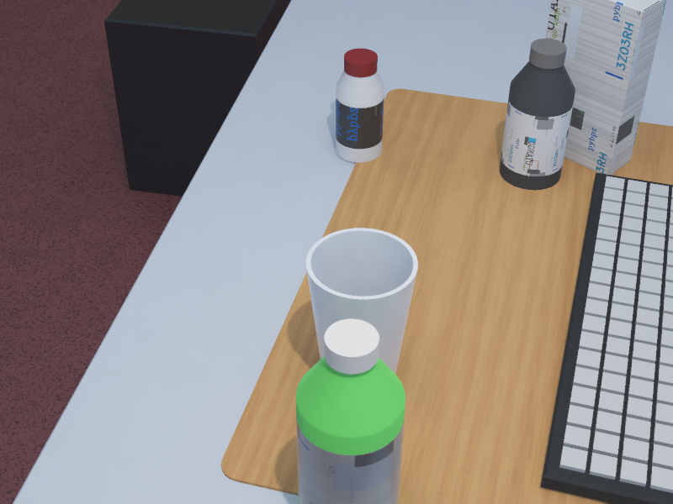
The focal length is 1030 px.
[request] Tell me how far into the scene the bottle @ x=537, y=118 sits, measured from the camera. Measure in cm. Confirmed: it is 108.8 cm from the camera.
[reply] It's 108.8 cm, as stated.
